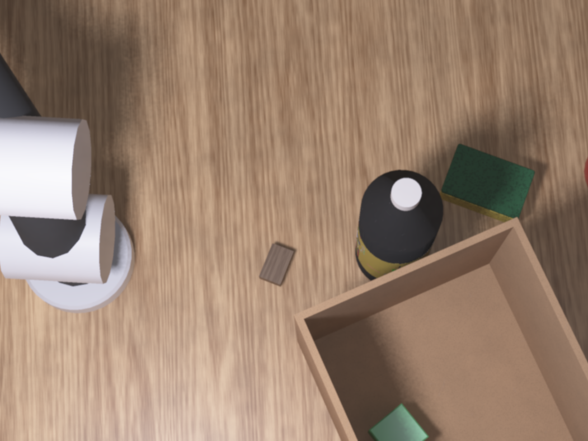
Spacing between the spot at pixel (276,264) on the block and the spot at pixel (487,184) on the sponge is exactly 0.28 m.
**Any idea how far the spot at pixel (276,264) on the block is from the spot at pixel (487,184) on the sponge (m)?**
0.28 m

